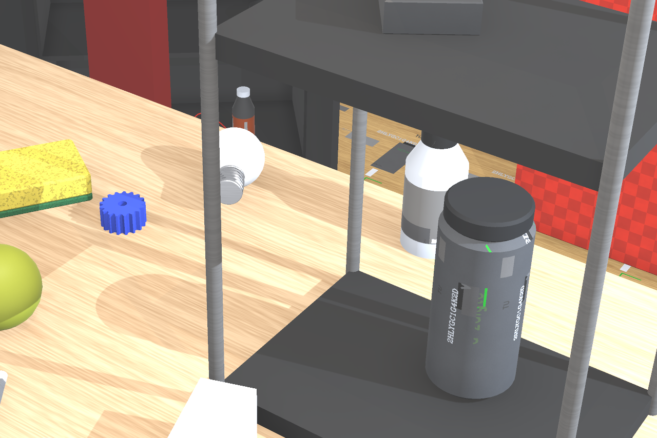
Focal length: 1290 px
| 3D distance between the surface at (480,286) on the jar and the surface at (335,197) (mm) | 328 |
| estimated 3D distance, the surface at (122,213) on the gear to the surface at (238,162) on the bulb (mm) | 111 |
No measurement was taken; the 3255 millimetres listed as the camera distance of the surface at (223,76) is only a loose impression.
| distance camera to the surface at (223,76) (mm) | 3138 |
